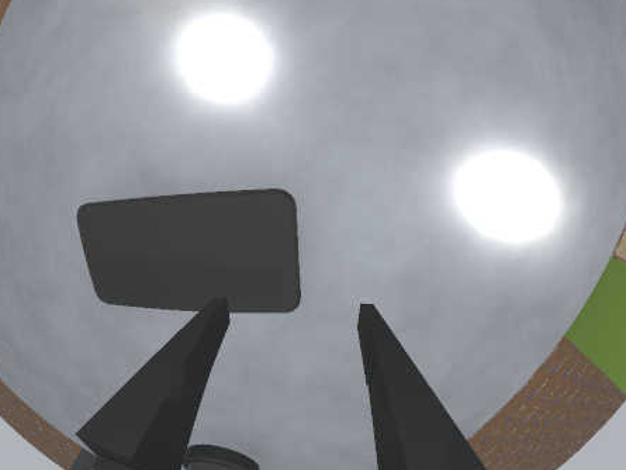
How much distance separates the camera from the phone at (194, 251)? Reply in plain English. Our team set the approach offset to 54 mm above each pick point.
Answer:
Measured from the camera, the phone at (194, 251) is 161 mm away.
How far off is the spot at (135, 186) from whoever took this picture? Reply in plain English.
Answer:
Seen from the camera, the spot at (135, 186) lies at a depth of 157 mm.
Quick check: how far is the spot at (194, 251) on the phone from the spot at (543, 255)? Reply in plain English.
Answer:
The spot at (194, 251) on the phone and the spot at (543, 255) are 253 mm apart.
